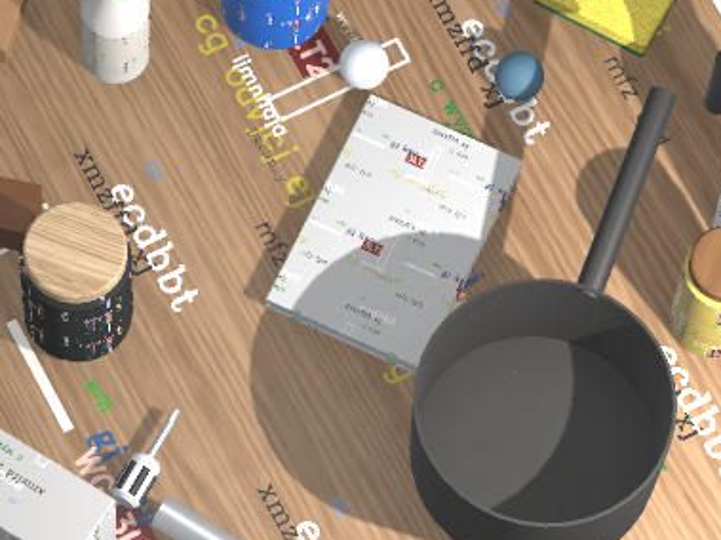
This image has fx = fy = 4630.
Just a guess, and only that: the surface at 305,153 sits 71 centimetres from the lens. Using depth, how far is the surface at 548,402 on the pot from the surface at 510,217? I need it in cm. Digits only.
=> 16
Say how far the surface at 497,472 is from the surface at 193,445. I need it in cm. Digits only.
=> 24
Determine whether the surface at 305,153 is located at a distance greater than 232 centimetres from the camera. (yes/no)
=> Yes
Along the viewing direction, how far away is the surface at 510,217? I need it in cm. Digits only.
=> 368
